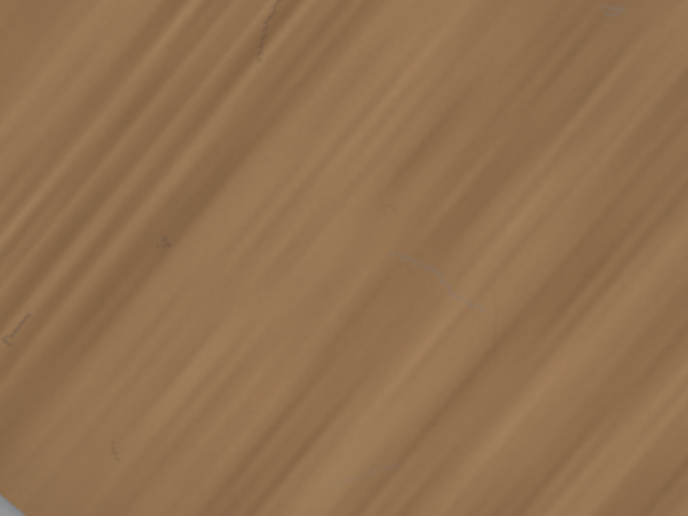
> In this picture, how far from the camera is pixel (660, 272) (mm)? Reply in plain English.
Around 183mm.
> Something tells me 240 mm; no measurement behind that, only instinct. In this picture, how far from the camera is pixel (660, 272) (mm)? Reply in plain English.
Somewhere near 183mm.
